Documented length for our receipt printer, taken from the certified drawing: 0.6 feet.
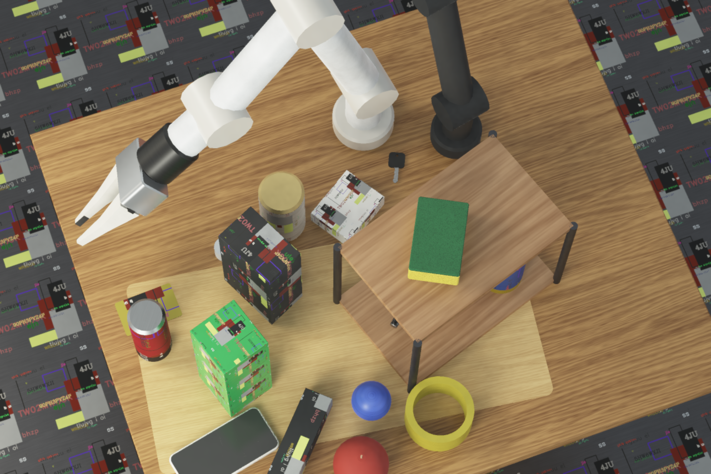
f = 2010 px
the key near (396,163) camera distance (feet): 9.8
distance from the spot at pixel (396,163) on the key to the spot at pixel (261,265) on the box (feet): 1.1
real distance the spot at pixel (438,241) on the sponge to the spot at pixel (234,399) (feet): 1.2
